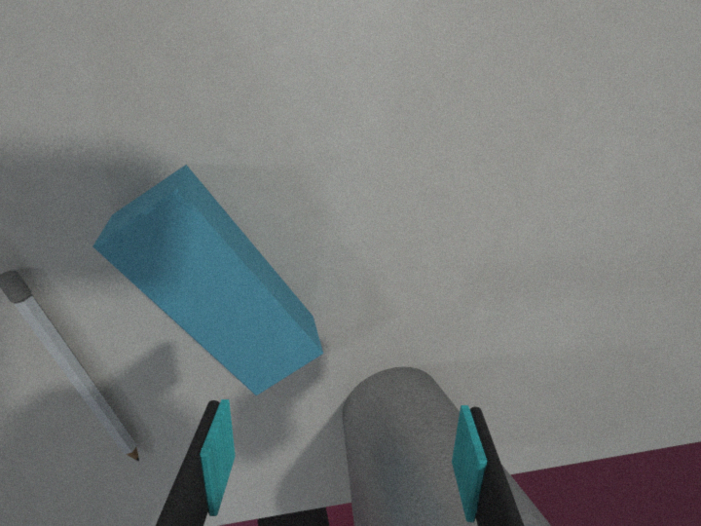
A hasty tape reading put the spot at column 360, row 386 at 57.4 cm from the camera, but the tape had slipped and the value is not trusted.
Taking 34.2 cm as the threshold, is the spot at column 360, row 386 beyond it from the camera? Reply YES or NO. NO
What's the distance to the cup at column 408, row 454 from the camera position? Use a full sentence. The scene depth at the cup at column 408, row 454 is 18.6 cm.
